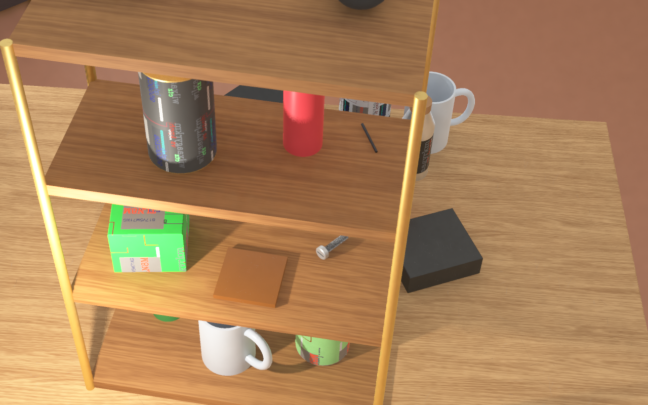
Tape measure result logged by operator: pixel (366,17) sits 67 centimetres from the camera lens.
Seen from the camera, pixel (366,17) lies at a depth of 67 centimetres.
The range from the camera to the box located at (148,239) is 82 centimetres.
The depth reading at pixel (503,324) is 99 centimetres.
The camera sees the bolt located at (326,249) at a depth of 86 centimetres.
